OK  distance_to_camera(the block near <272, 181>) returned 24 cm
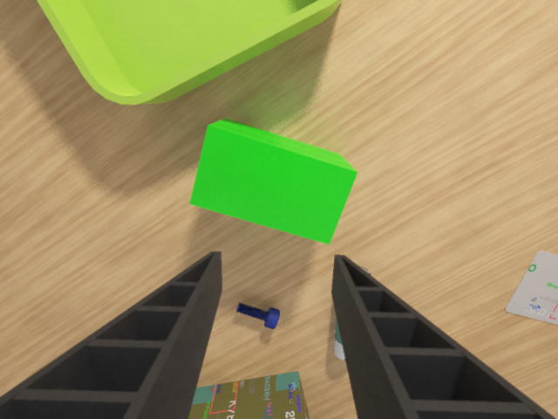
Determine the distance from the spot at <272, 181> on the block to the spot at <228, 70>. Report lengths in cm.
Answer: I get 11.4 cm.
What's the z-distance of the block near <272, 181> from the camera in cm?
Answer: 24 cm, as you mentioned.
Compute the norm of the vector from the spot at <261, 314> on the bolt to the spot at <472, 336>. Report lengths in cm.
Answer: Straight line: 23.6 cm.
